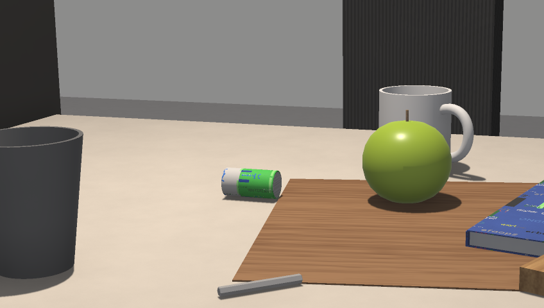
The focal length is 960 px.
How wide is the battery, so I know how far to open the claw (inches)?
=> 1 inch
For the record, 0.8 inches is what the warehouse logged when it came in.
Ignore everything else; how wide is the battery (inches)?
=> 0.8 inches
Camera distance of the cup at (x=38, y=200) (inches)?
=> 20.9 inches
